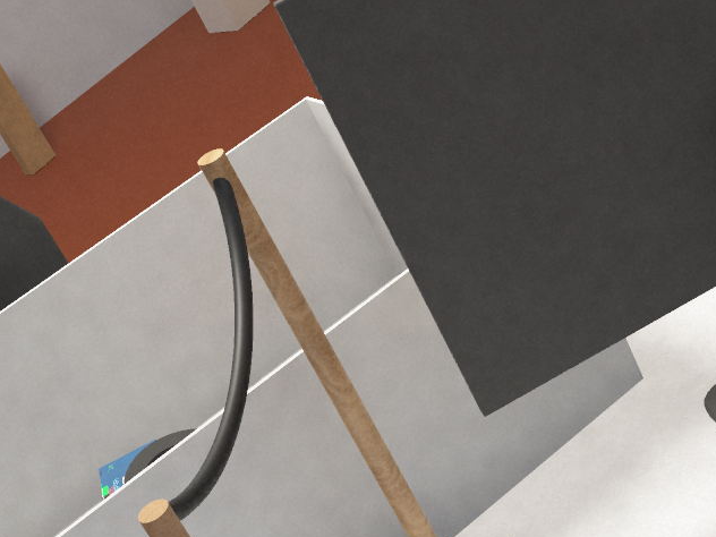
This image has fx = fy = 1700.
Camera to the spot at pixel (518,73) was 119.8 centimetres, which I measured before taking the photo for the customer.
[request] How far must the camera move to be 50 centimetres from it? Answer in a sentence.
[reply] It works out to 69.8 centimetres.
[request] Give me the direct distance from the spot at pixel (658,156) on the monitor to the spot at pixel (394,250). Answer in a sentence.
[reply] I get 61.8 centimetres.
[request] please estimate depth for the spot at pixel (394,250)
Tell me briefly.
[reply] 183.9 centimetres from the camera.
